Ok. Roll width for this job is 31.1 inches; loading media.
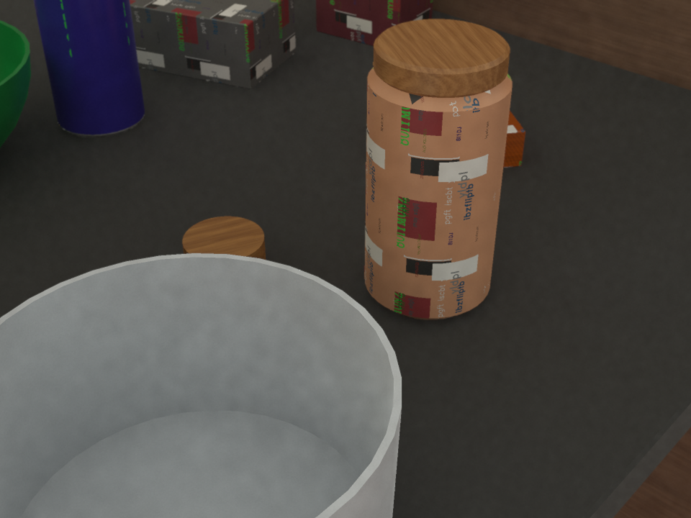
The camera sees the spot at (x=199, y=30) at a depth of 30 inches.
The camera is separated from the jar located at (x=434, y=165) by 18.2 inches.
